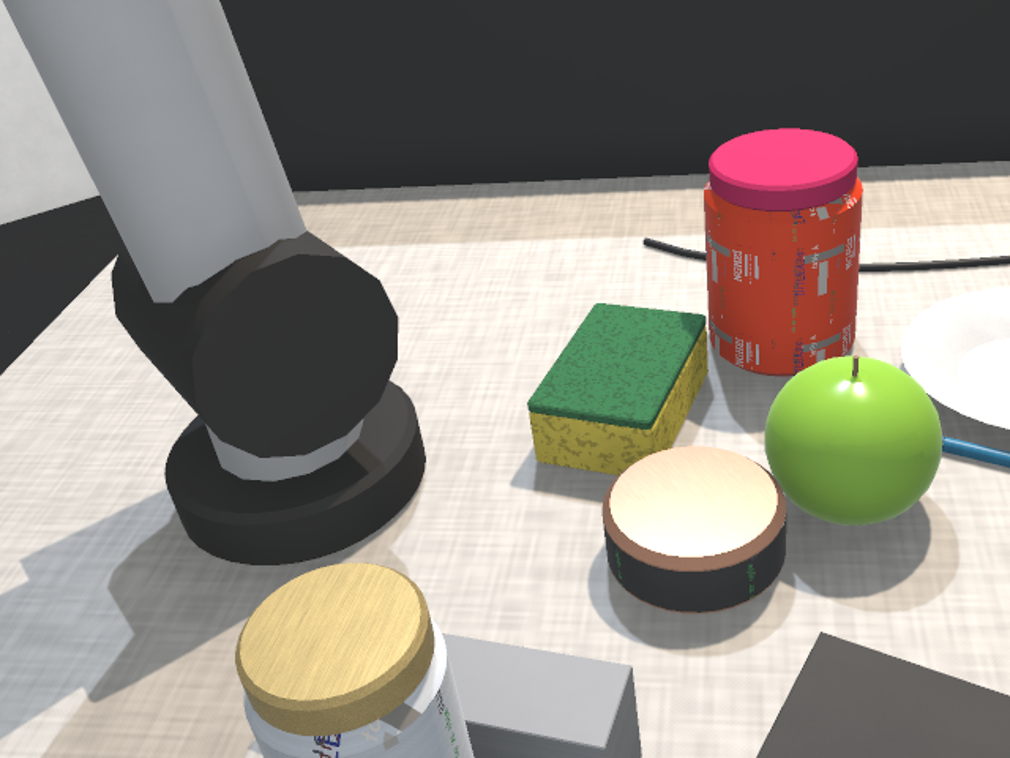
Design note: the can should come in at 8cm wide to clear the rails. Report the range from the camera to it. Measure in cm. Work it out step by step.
Physical span ≈ 8.0 cm
Endpoints: (605, 530), (785, 530)
Apparent span = 785 - 605 = 180 px
Focal length ≈ 1080 px
Depth = focal length * physical span / apparent span = 1080 * 8.0 / 180 = 48.0 cm
